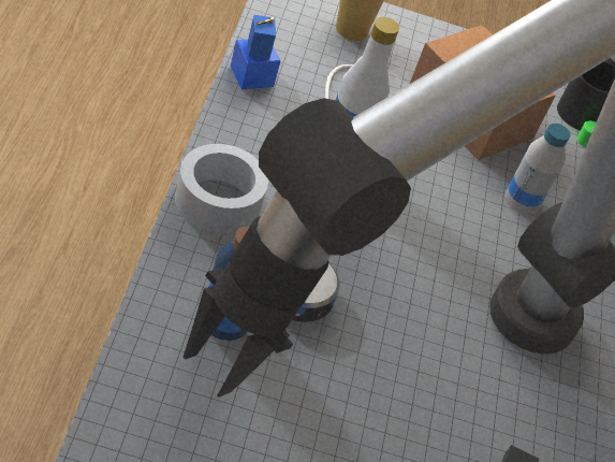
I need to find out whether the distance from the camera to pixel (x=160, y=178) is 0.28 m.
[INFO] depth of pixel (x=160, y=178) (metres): 2.34
